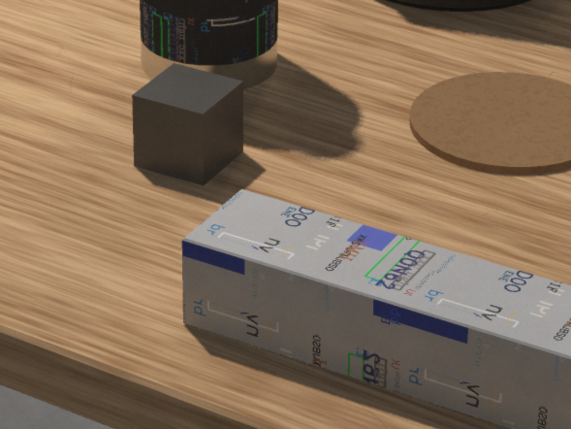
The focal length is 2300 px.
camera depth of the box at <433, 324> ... 86 centimetres
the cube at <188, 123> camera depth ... 101 centimetres
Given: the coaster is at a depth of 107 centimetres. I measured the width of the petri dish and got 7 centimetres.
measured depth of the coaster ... 107 centimetres
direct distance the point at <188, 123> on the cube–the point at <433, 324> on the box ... 20 centimetres
